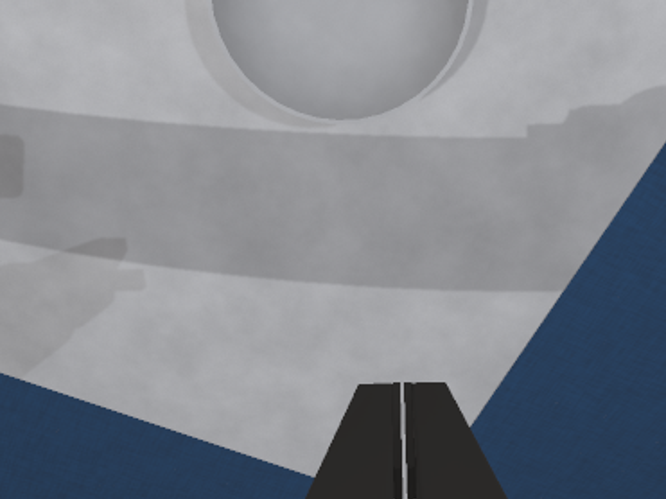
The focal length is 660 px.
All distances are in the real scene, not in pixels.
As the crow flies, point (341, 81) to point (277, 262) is 16 cm.
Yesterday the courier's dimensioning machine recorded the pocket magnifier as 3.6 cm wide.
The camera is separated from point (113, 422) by 161 cm.
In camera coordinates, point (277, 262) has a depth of 52 cm.
